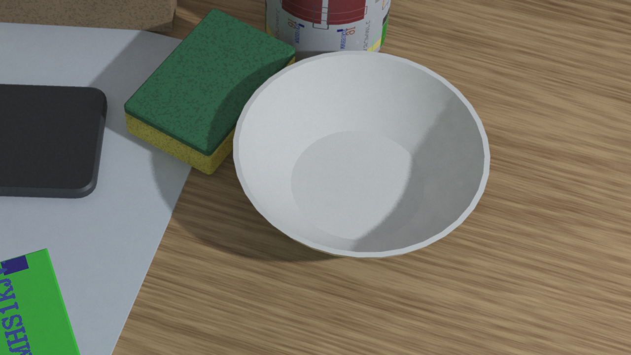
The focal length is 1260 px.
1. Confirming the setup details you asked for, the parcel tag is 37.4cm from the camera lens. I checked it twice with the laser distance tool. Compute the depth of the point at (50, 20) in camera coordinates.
About 75.2cm
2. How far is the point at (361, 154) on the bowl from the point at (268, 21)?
About 10cm
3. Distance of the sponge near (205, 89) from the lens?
About 70.1cm
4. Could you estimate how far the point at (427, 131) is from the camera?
About 70.6cm
